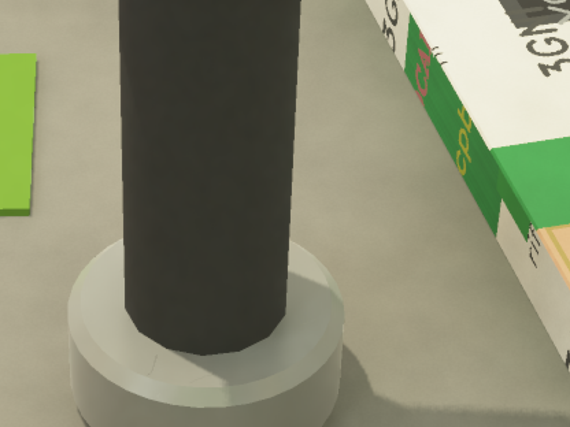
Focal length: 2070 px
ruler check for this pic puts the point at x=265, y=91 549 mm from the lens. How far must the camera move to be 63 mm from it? 486 mm.
